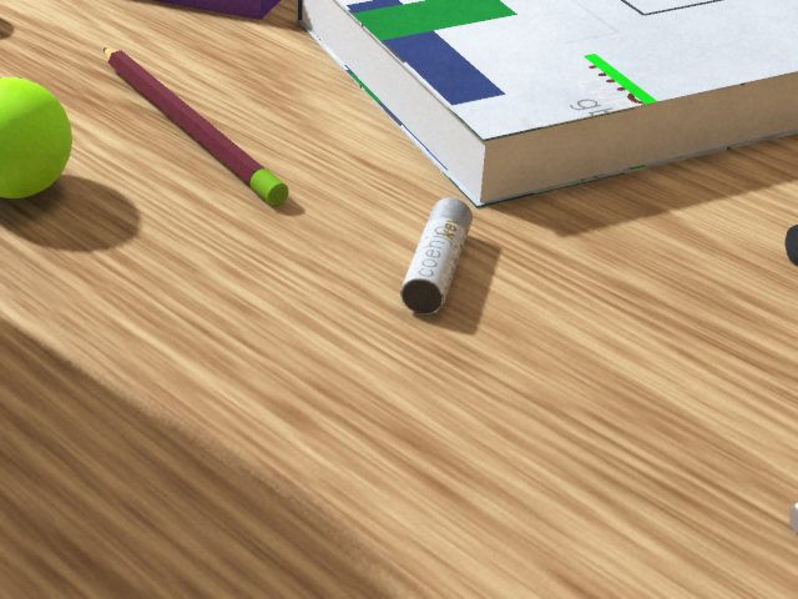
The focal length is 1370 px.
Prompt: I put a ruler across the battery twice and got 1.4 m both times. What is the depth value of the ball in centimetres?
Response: 47 centimeters

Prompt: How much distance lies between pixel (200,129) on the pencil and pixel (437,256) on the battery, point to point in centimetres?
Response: 12.5 centimeters

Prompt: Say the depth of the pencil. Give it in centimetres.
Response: 52.3 centimeters

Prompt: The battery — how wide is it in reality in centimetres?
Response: Roughly 1.4 centimeters. The 1.4 m figure must have the wrong number or unit.

